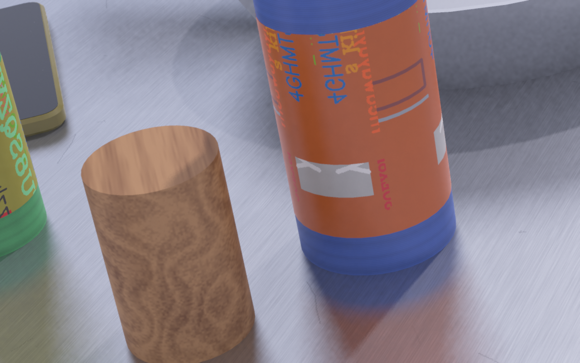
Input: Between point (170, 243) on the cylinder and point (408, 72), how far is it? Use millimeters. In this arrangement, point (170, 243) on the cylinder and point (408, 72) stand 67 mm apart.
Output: 67 mm
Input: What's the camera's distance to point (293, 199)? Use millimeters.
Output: 372 mm
